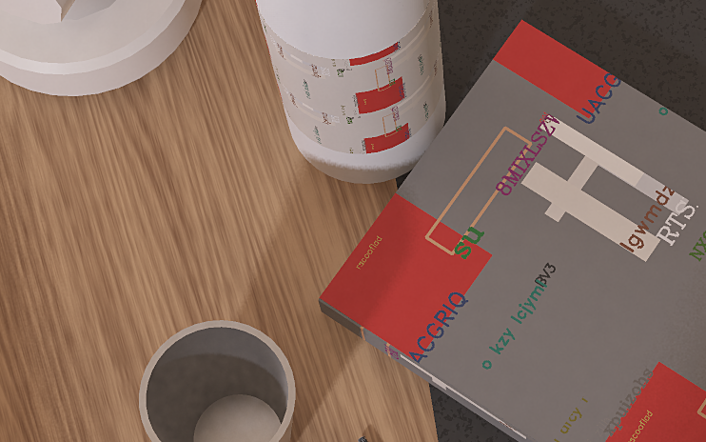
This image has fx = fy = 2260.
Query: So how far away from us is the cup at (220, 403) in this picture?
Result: Maybe 103.5 cm.
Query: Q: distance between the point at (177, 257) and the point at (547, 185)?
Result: My estimate is 17.7 cm.
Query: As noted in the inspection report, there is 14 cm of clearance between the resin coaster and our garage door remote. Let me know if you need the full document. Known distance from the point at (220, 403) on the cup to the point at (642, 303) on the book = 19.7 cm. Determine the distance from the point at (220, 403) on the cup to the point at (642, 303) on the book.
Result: The stated value is 19.7 cm.
